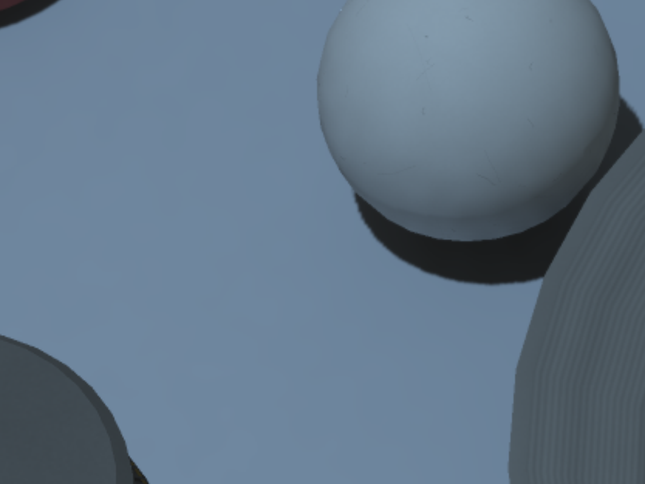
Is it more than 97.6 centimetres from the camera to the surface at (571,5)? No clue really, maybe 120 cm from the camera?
No.
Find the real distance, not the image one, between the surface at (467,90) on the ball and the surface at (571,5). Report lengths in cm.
2.8 centimetres.
